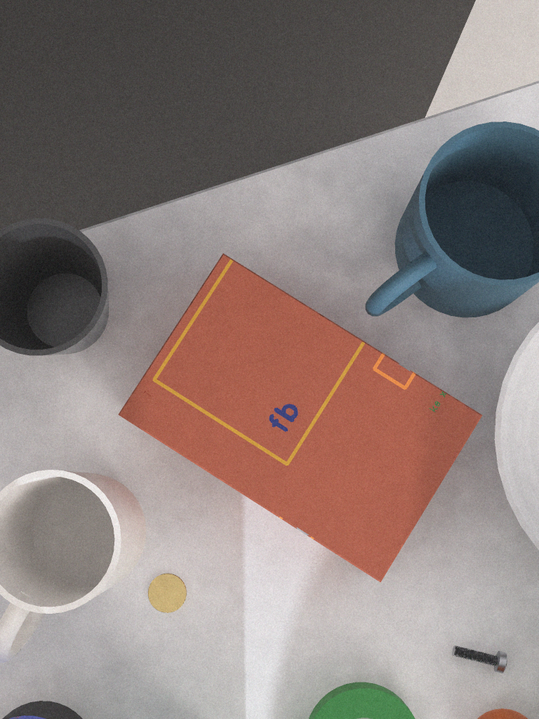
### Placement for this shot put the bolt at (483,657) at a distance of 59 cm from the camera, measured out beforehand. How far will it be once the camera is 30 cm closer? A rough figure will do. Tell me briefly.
That would be 29 cm.

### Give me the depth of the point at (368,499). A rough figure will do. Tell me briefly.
It's 55 cm away.

